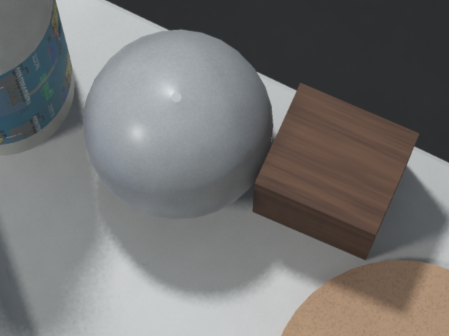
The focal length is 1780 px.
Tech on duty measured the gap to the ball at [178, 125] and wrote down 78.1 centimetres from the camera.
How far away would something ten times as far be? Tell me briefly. It works out to 781 centimetres.
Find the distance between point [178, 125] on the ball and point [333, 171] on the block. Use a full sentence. The straight-line distance between point [178, 125] on the ball and point [333, 171] on the block is 7.8 centimetres.
